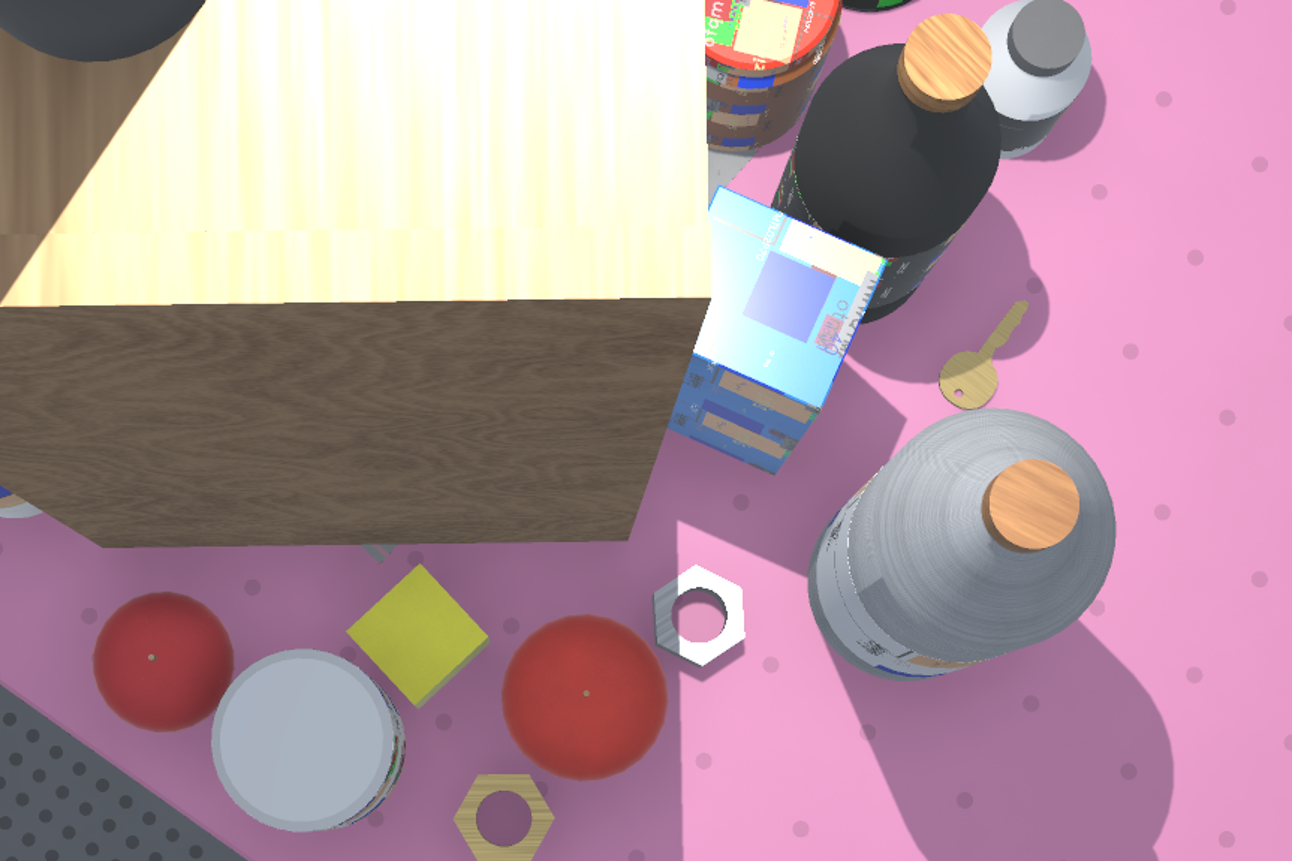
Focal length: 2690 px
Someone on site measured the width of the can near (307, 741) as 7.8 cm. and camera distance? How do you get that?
True size = 7.8 cm (your figure)
Edge pixels: (234, 683), (380, 804)
Size in the image = sqrt((380 - 234)^2 + (804 - 683)^2) = 190 px
Depth = focal length * true size / size in the image = 2690 * 7.8 / 190 = 110.4 cm
